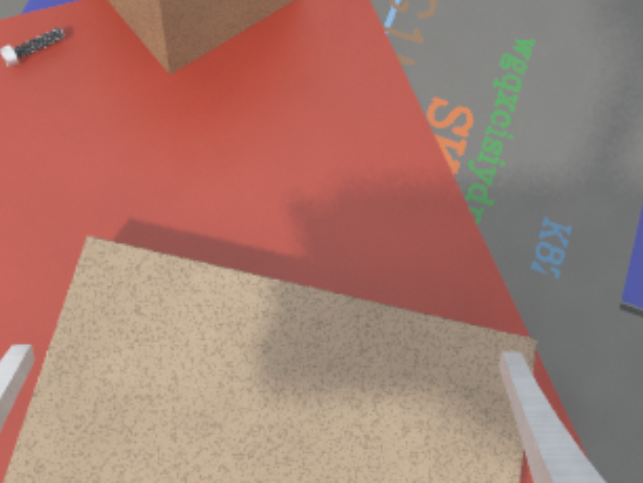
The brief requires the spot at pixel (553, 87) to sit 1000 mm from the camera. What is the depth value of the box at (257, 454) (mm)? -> The depth is 290 millimeters.
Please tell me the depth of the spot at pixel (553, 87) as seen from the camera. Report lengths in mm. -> The camera is 397 millimeters from the spot at pixel (553, 87).
